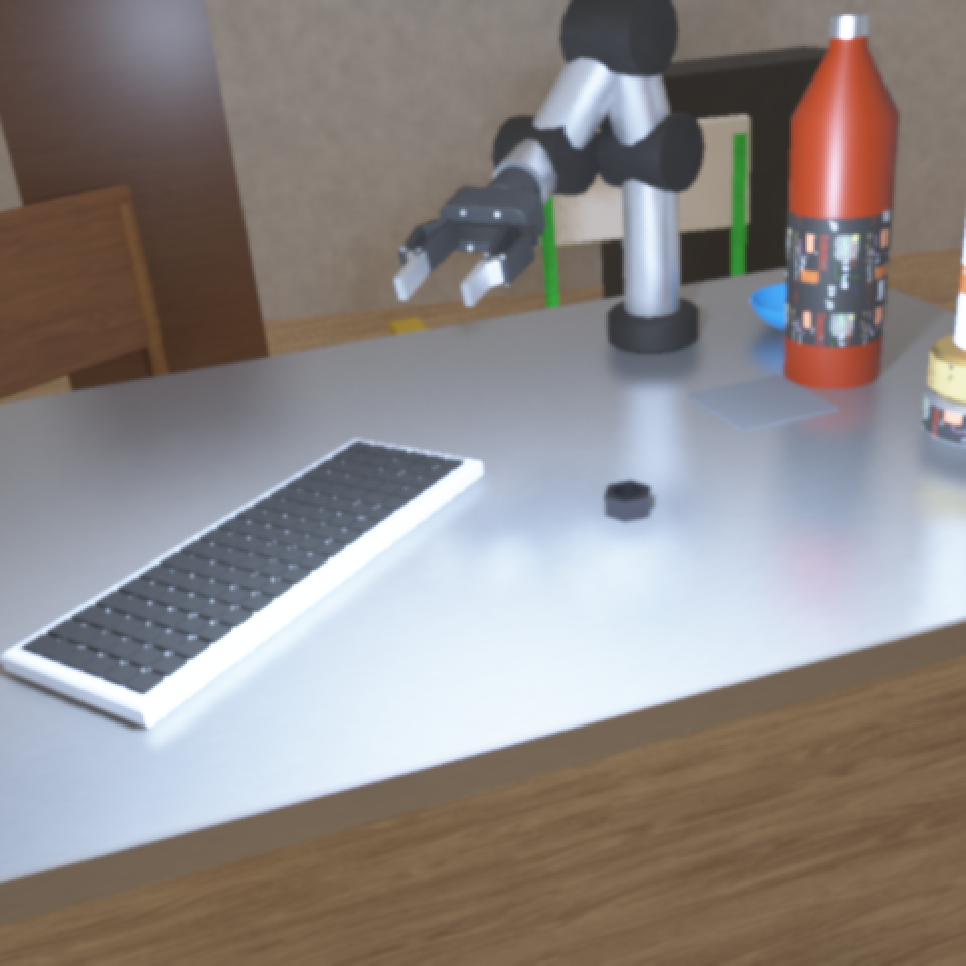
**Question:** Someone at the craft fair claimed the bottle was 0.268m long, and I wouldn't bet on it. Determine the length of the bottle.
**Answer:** approximately 0.312m

